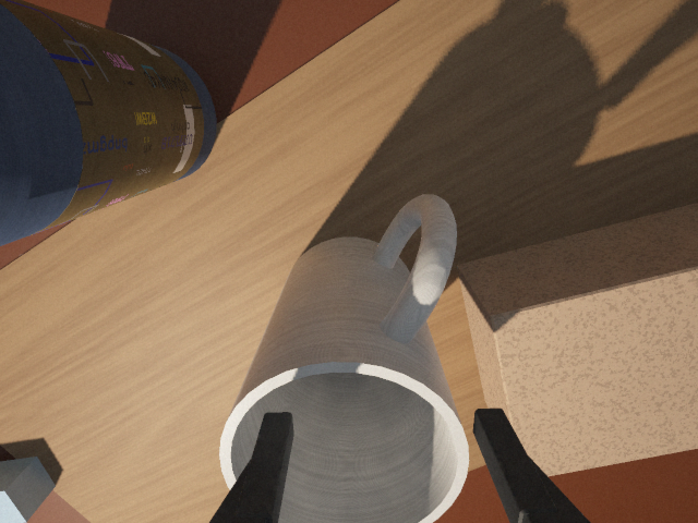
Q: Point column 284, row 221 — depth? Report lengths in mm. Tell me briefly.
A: 183 mm from the camera.
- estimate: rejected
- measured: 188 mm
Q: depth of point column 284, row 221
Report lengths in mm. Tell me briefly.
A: 188 mm from the camera.
